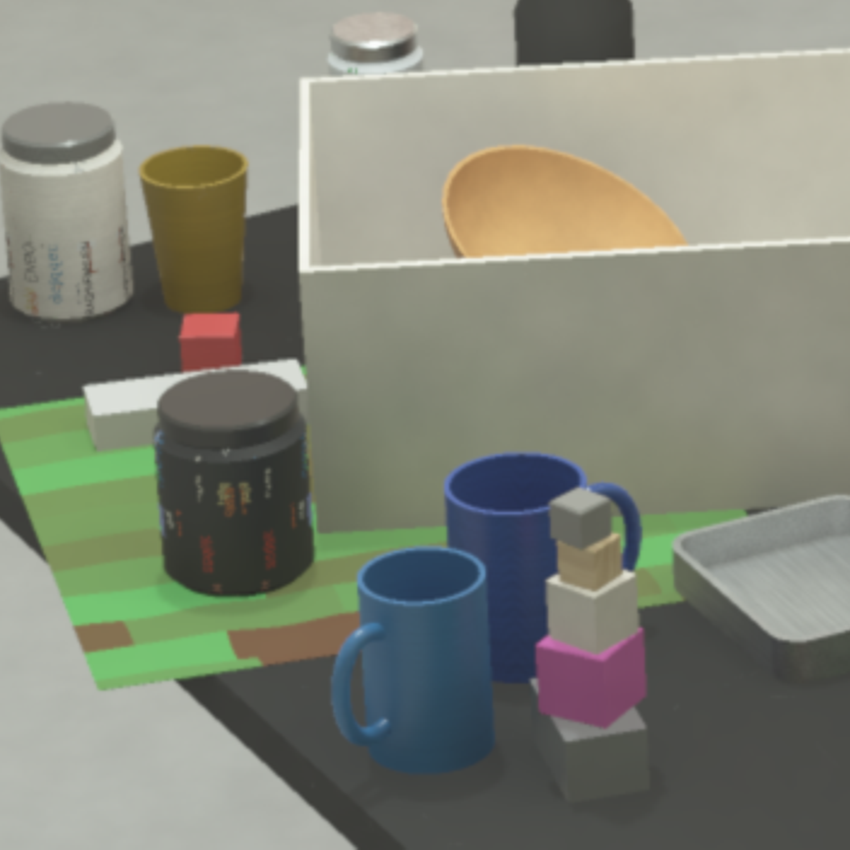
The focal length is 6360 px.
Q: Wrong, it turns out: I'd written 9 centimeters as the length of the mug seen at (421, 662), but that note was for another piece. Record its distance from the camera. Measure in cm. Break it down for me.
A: Physical size ≈ 12.6 cm
Edge pixels: (403, 548), (416, 774)
Apparent size = √((416 − 403)² + (774 − 548)²) = 226 px
Depth = focal length × physical size / apparent size = 6360 × 12.6 / 226 = 354.6 cm
